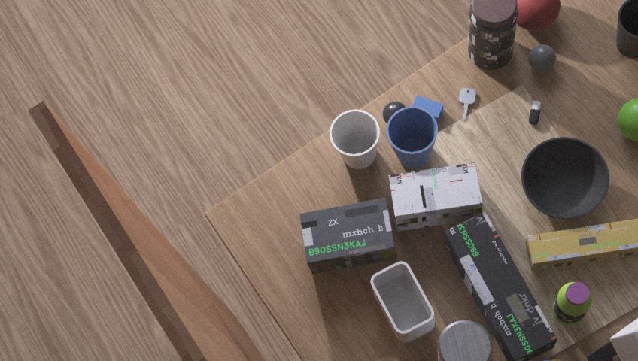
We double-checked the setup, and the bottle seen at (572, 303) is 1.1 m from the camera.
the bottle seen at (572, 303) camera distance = 1.1 m
